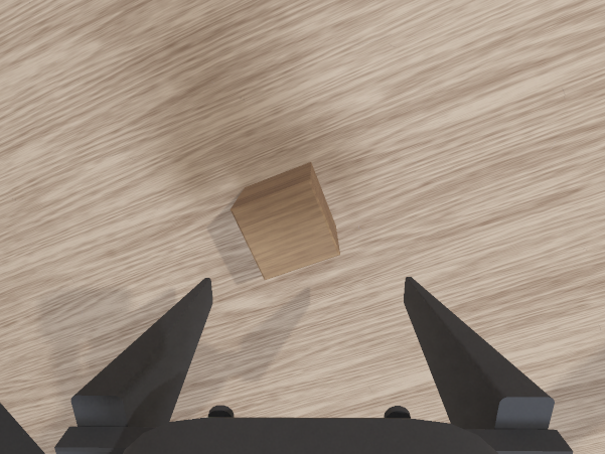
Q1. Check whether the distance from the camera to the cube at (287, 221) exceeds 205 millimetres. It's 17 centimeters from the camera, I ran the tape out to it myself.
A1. nope

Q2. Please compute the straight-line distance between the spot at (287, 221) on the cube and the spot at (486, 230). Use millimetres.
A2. The vector from the spot at (287, 221) on the cube to the spot at (486, 230) has a length of 119 millimetres.

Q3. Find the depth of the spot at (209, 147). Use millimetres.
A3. Along the camera's viewing axis, the spot at (209, 147) is 198 millimetres out.

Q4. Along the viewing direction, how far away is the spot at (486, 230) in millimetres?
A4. The camera sees the spot at (486, 230) at a depth of 211 millimetres.

